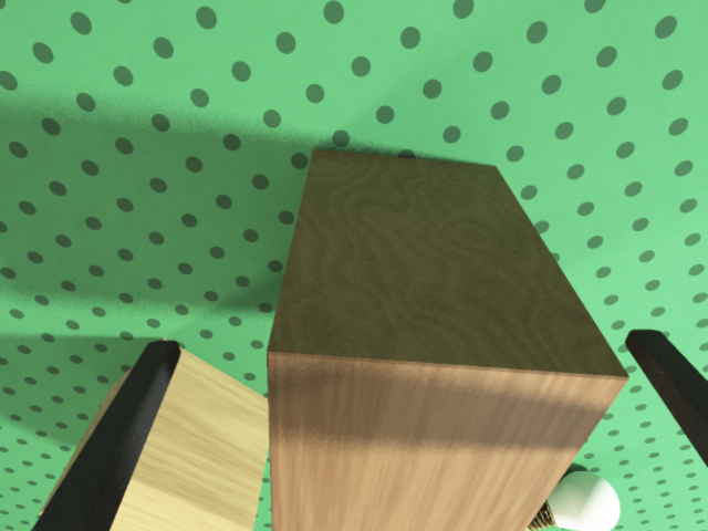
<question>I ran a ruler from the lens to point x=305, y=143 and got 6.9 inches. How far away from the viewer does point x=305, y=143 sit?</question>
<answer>6.9 inches</answer>
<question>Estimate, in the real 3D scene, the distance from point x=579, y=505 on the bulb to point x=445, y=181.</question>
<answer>About 9.8 inches</answer>
